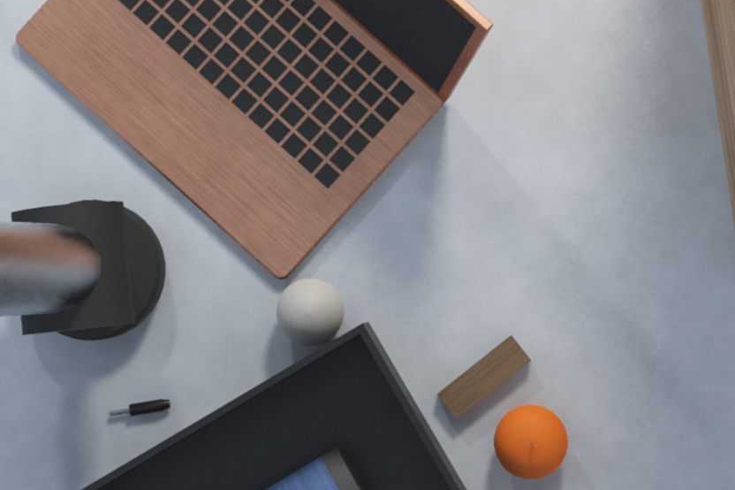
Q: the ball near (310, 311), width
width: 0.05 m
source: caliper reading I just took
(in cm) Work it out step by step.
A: Actual size ≈ 5.0 cm (from the question)
Answer: 5.0 cm
